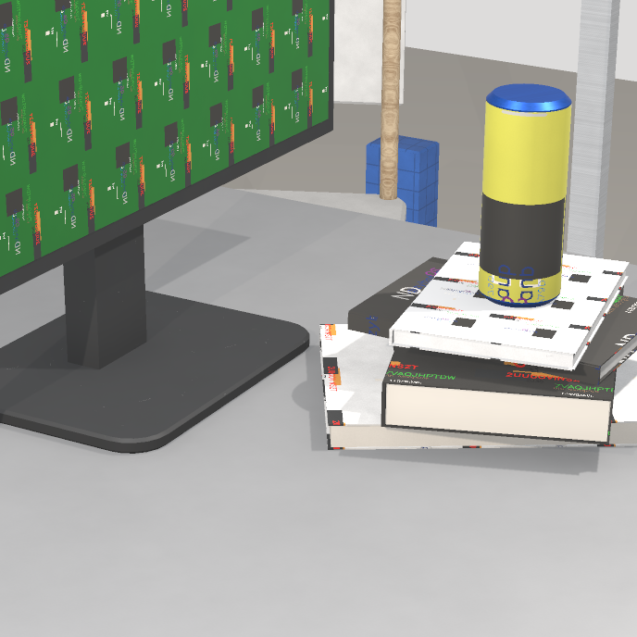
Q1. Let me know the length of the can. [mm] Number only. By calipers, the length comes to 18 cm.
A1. 180

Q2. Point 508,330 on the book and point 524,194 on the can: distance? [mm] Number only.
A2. 108

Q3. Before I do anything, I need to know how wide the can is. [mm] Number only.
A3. 67

